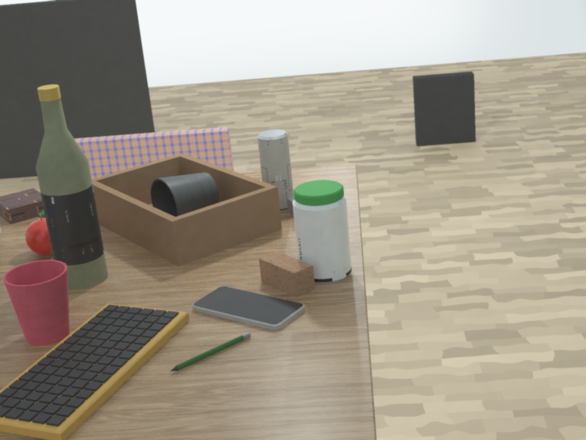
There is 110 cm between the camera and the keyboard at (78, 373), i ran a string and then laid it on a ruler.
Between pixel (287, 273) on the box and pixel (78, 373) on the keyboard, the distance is 30.5 cm.
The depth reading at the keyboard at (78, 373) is 110 cm.
